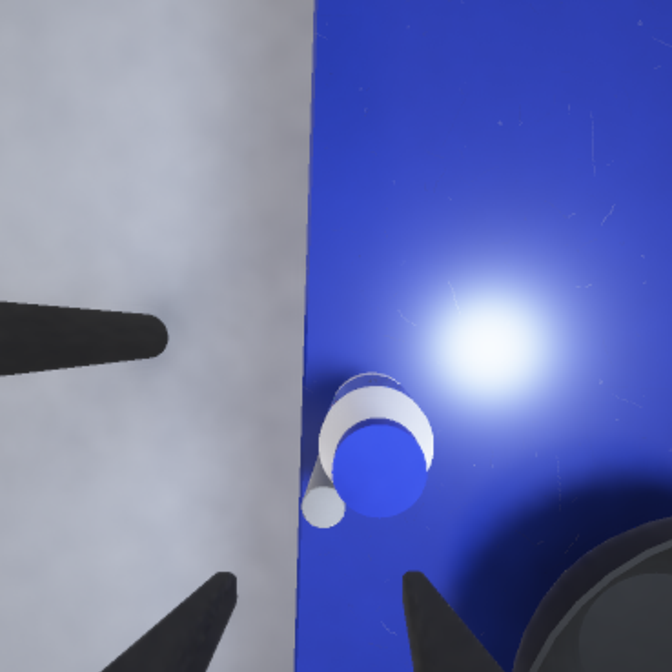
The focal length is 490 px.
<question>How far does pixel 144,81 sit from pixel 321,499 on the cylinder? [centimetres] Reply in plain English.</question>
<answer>Straight-line distance, pixel 321,499 on the cylinder to pixel 144,81: 104.9 cm.</answer>
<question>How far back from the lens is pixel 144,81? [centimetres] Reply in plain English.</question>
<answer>Seen from the camera, pixel 144,81 lies at a depth of 101.3 cm.</answer>
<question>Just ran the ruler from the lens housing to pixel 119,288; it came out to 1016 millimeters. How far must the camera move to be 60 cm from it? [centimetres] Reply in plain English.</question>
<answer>That would be 41.6 cm.</answer>
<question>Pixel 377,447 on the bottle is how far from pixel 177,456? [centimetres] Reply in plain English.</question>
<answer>The straight-line distance between pixel 377,447 on the bottle and pixel 177,456 is 95.5 cm.</answer>
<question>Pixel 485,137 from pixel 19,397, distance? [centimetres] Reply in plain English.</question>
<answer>In the real scene, pixel 485,137 and pixel 19,397 are separated by 108.8 cm, point to point.</answer>
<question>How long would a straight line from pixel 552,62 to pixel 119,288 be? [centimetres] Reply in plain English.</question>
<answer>A string stretched from pixel 552,62 to pixel 119,288 would measure 93.5 cm.</answer>
